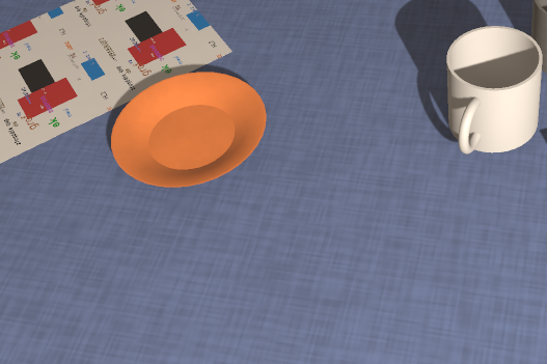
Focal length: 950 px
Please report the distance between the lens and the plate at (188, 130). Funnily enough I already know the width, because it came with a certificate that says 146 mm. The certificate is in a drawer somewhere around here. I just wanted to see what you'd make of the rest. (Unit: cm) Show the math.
Actual span ≈ 14.6 cm, as given
Opposite edges: (113, 154), (263, 104)
Span in pixels = √((263 - 113)² + (154 - 104)²) = 158 px
Distance from the camera = focal length × actual span / span in pixels = 950 × 14.6 / 158 = 87.8 cm
